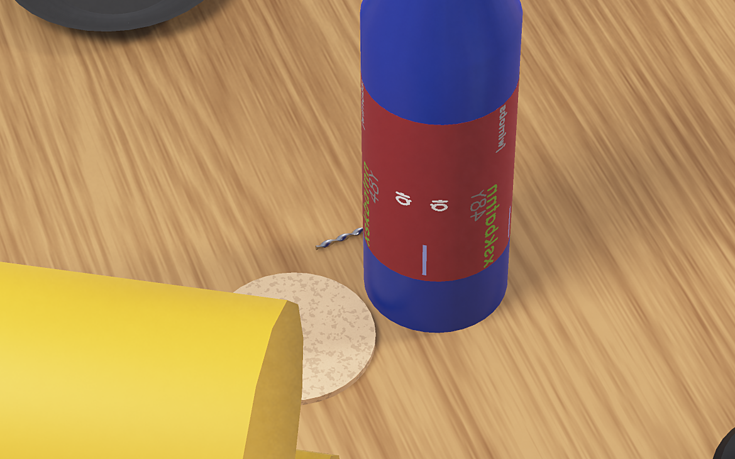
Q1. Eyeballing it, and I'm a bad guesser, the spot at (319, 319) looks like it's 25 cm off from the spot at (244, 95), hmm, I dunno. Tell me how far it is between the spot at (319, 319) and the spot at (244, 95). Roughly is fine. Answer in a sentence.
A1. I get 18 cm.

